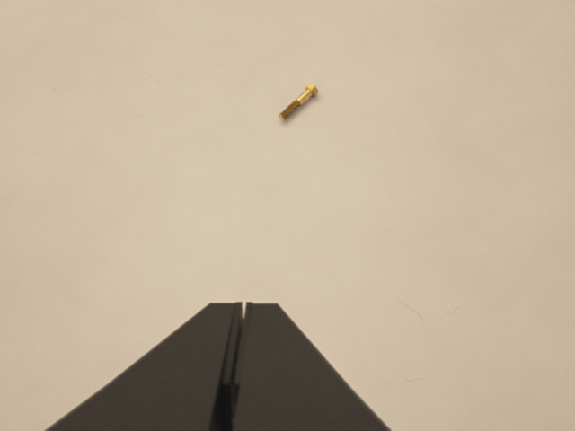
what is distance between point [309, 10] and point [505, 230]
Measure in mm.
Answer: around 164 mm
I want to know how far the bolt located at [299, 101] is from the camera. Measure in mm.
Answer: around 271 mm
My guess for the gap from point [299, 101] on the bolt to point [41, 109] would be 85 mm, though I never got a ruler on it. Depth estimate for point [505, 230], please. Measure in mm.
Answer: around 227 mm
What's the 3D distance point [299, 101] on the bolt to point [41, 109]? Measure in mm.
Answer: around 143 mm
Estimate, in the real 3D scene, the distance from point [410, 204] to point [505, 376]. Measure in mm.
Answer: around 79 mm
